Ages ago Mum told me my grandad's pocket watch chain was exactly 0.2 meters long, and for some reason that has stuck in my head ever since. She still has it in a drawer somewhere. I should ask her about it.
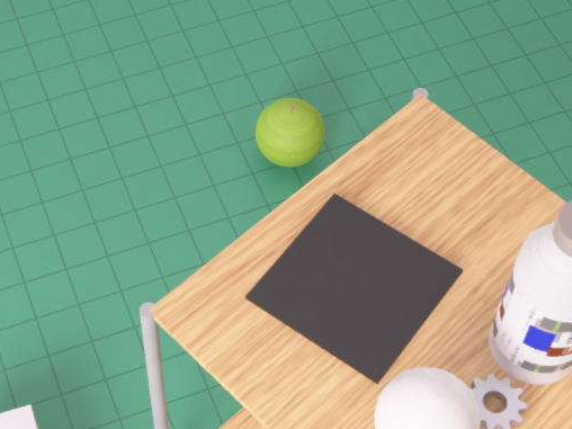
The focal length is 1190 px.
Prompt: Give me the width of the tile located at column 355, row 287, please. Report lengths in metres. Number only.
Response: 0.1

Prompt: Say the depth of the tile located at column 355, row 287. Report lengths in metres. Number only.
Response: 0.73

